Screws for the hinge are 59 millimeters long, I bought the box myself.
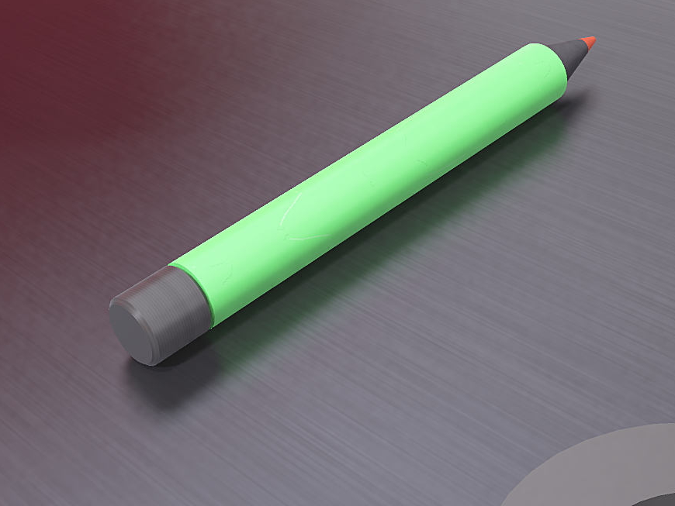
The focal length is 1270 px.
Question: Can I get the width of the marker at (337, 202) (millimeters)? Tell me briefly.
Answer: The true width of the marker at (337, 202) is 14 millimeters.

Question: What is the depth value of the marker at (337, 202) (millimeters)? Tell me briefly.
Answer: The distance between the lens and the marker at (337, 202) is 260 millimeters.

